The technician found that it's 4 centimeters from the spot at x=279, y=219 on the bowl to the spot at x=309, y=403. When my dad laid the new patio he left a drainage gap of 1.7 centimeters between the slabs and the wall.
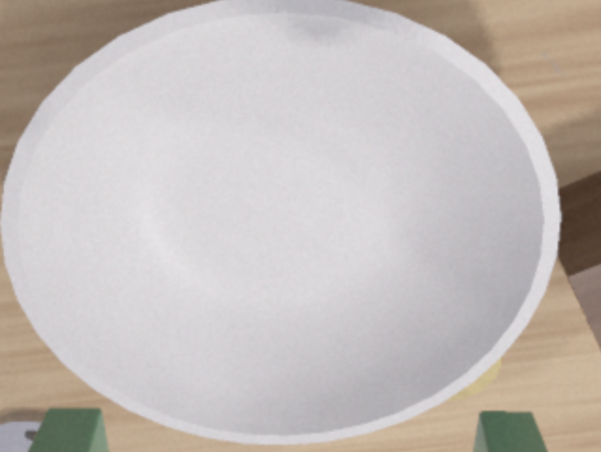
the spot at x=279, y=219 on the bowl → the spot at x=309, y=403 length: 4 centimeters.
